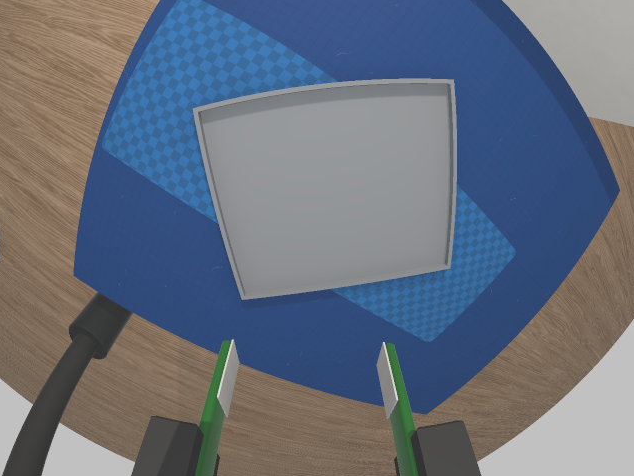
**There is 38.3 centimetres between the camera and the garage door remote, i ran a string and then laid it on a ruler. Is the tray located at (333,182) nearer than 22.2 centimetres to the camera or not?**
no

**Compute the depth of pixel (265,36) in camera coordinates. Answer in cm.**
roughly 23.8 centimetres

